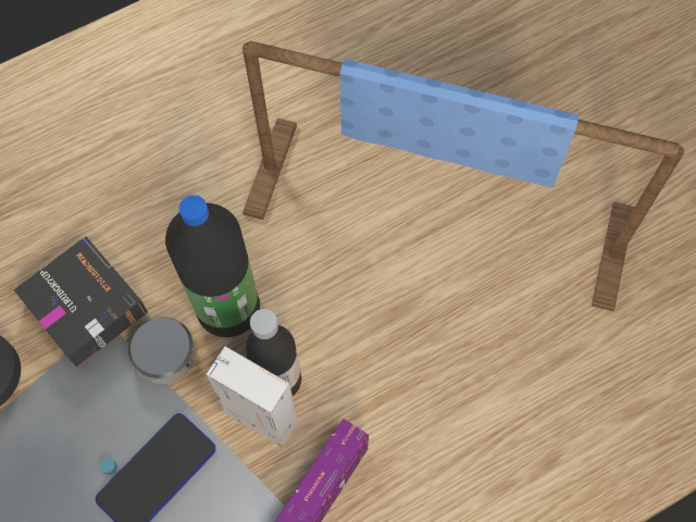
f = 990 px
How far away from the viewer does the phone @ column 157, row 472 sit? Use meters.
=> It's 1.257 metres away.
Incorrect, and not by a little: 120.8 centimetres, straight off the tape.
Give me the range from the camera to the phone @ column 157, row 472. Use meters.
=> 1.208 metres, as you mentioned.
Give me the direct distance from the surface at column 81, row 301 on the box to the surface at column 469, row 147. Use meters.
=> It comes to 0.524 metres.
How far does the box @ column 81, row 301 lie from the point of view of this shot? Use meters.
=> That's 1.256 metres.
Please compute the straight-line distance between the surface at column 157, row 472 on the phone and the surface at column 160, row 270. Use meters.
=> 0.272 metres
